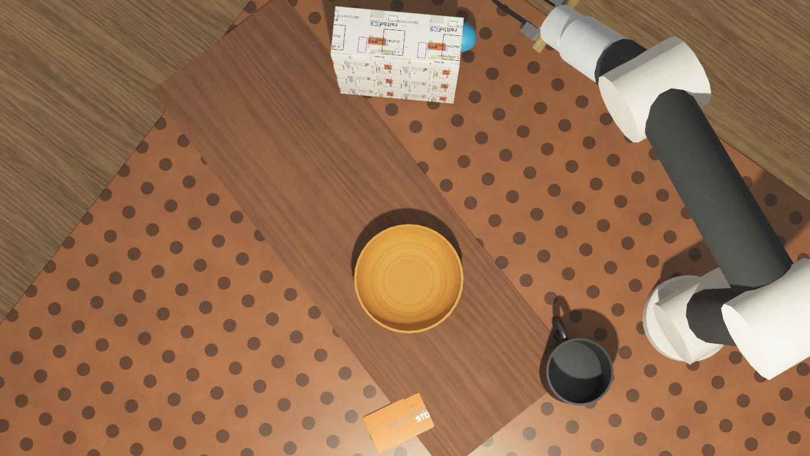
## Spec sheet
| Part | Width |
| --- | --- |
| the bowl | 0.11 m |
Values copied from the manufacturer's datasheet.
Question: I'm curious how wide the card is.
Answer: Approximately 0.04 m

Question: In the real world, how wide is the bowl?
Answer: 0.11 m

